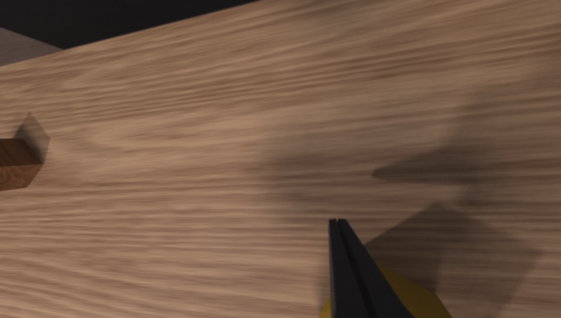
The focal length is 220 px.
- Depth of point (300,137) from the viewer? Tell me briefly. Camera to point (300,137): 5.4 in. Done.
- The camera is separated from point (300,137) by 5.4 in.
